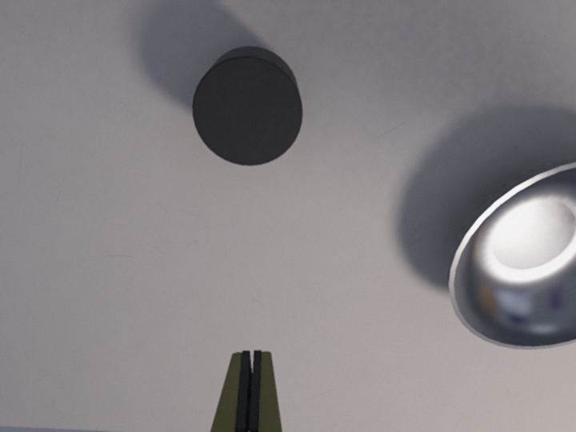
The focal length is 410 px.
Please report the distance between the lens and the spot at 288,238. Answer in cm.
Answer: about 28.2 centimeters
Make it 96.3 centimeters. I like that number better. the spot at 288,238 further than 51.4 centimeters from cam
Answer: no
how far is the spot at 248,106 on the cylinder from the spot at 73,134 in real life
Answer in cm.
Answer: about 11.7 centimeters
